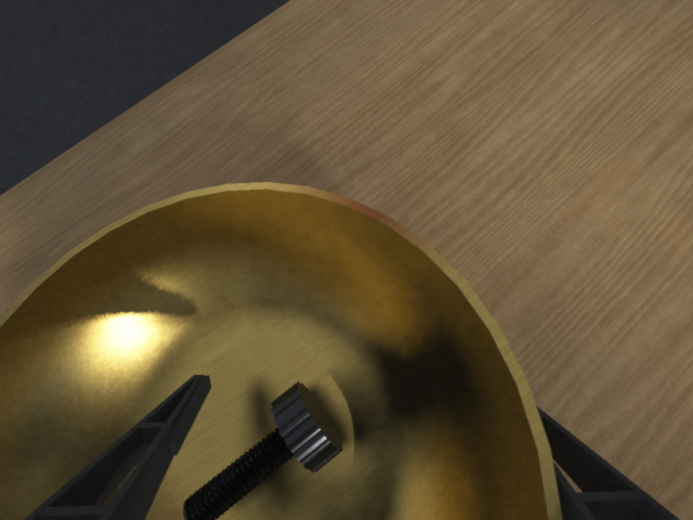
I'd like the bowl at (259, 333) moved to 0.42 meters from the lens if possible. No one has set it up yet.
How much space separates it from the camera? 0.152 meters.
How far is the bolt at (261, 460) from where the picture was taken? 0.117 meters.
